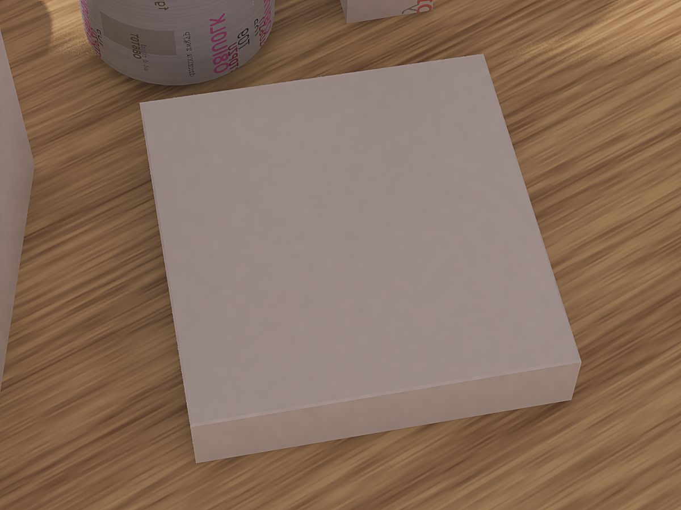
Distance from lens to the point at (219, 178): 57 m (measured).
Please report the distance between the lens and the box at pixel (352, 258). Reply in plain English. Estimated at 55 cm.
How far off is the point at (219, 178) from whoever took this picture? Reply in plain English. 57 m can't be right. It looks like about 56.8 cm.
